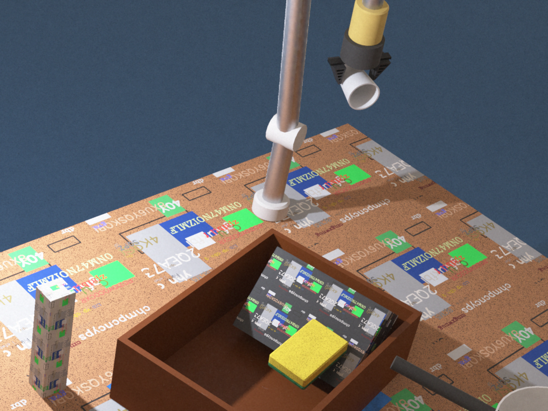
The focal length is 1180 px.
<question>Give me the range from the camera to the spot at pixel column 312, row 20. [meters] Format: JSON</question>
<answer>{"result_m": 4.67}</answer>
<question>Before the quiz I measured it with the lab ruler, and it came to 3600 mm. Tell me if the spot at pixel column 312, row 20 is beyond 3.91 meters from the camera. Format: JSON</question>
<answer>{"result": false}</answer>
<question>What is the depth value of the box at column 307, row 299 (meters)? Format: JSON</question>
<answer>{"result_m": 1.45}</answer>
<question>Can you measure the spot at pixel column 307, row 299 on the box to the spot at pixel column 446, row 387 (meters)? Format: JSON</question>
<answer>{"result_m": 0.21}</answer>
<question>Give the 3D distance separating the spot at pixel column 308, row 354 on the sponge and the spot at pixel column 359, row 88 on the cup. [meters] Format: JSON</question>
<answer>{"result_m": 0.61}</answer>
